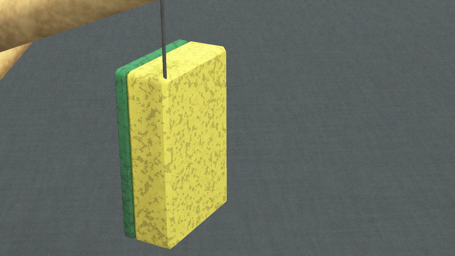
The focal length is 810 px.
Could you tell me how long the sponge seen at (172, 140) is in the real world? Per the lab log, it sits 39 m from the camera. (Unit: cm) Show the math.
39 m can't be right, so I'll go by the picture.
Distance from the camera ≈ 39.3 cm
Edge pixels: (170, 43), (171, 248)
Size in pixels = sqrt((171 - 170)^2 + (248 - 43)^2) = 205 px
True size = distance from the camera * size in pixels / focal length = 39.3 * 205 / 810 = 9.9 cm
